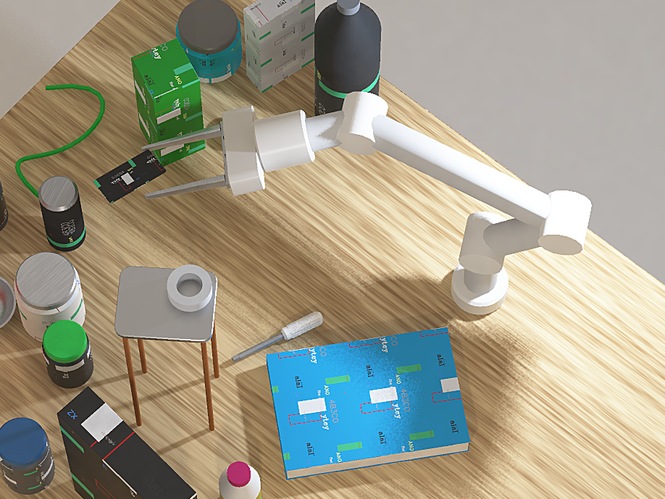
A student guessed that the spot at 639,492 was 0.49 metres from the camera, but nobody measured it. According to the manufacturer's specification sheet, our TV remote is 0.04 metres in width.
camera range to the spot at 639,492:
3.57 metres
